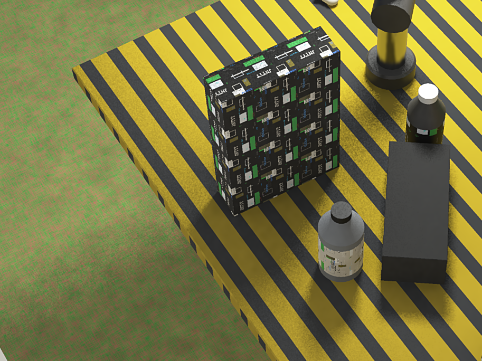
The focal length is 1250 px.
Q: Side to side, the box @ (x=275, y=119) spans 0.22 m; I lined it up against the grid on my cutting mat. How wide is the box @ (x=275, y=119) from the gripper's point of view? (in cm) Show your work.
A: True span ≈ 22.0 cm (from the question)
So the width is 22.0 cm.
